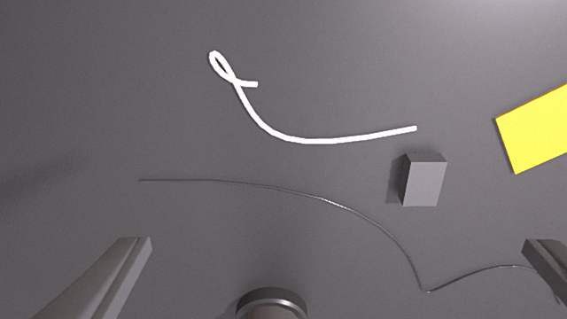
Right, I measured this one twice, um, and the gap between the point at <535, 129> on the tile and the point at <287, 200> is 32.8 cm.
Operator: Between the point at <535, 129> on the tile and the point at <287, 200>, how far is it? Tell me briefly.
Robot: 32.8 cm
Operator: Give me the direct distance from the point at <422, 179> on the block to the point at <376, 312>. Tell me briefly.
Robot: Straight line: 29.5 cm.
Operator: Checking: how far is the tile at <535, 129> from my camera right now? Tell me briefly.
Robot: The depth is 43.6 cm.
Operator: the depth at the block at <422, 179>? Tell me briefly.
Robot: That's 45.1 cm.
